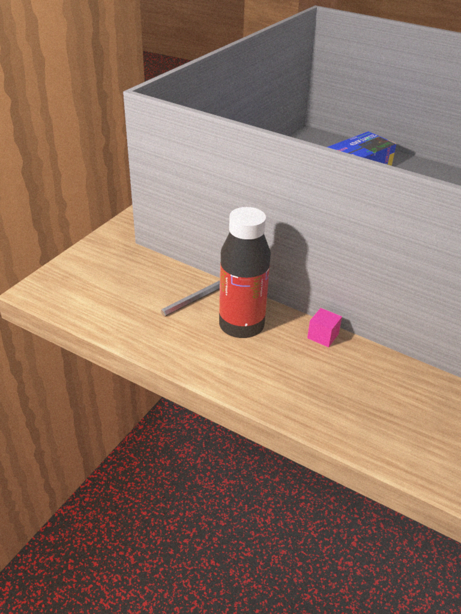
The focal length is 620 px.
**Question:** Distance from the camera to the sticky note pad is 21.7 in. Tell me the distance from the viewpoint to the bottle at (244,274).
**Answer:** It's about 20.6 in away.

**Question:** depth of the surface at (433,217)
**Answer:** Maybe 18.6 in.

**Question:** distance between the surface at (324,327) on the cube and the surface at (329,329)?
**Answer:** Somewhere around 0.2 in.

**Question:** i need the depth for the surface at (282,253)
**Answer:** Depth: 22.6 in.

